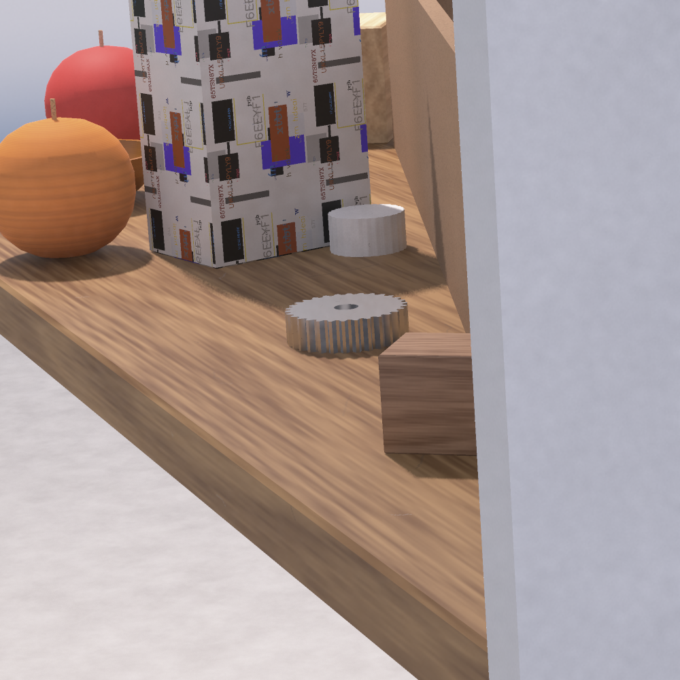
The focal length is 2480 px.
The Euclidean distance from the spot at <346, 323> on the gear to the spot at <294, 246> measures 20.9 centimetres.
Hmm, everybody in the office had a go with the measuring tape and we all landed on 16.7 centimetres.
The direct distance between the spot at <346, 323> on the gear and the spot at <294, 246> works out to 16.7 centimetres.
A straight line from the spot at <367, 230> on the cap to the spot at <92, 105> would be 27.6 centimetres long.
